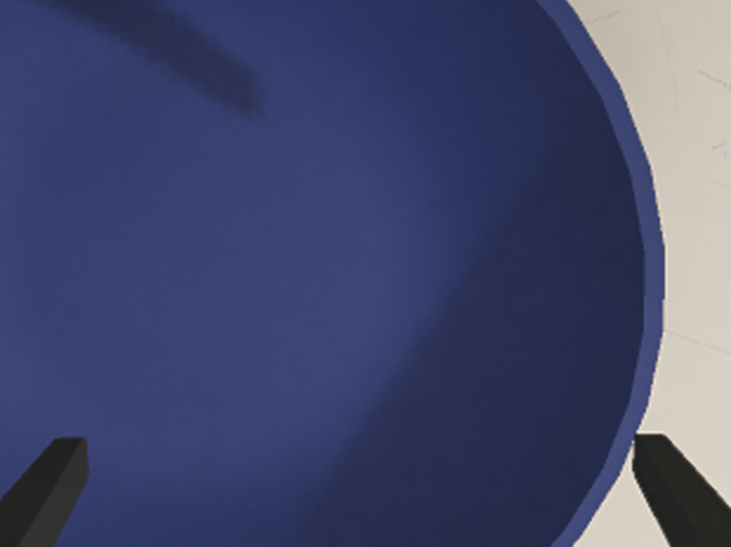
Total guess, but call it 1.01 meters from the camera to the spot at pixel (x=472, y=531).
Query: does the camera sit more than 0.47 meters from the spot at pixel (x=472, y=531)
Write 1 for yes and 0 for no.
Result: 0
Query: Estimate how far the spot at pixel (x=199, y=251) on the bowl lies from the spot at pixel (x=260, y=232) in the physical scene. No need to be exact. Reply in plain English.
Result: Straight-line distance, the spot at pixel (x=199, y=251) on the bowl to the spot at pixel (x=260, y=232): 0.01 meters.
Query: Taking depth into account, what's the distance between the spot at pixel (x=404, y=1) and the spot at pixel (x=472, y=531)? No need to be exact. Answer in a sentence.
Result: In the real scene, the spot at pixel (x=404, y=1) and the spot at pixel (x=472, y=531) are separated by 0.09 meters, point to point.
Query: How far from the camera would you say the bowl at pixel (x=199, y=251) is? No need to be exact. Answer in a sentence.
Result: The depth at the bowl at pixel (x=199, y=251) is 0.18 meters.
